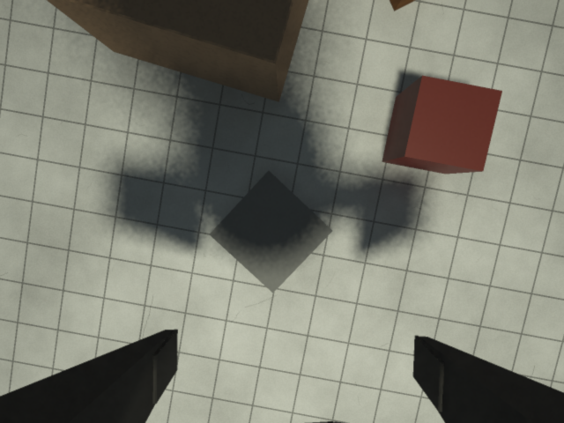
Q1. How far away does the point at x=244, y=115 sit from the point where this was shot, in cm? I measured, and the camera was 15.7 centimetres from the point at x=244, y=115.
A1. 15.7 centimetres.

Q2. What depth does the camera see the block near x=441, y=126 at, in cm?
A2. 12.6 centimetres.

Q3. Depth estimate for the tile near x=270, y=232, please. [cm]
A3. 15.9 centimetres.

